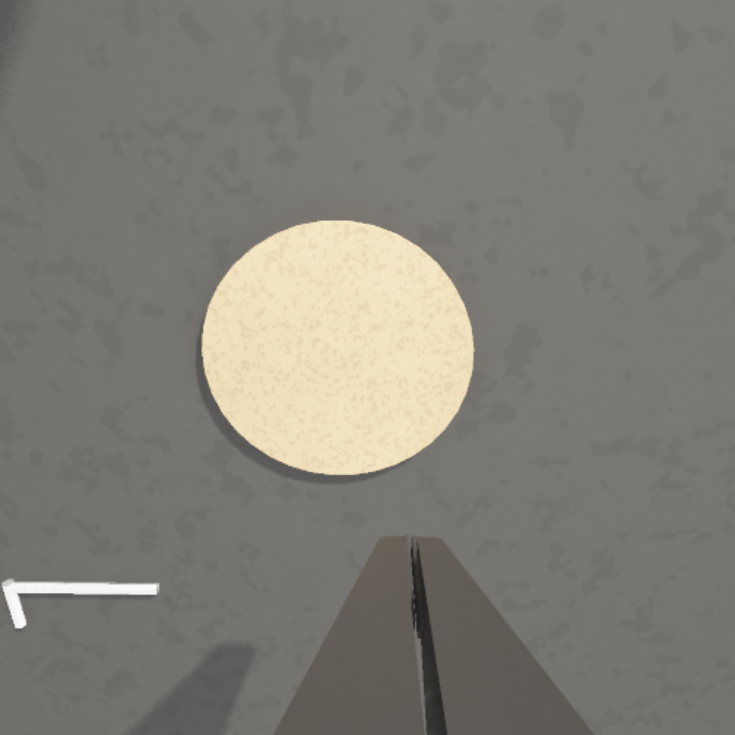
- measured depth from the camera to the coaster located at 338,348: 16.6 centimetres
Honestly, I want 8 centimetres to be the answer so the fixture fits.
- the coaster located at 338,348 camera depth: 16.6 centimetres
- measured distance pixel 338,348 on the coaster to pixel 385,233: 3.8 centimetres
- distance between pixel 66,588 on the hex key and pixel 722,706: 28.8 centimetres
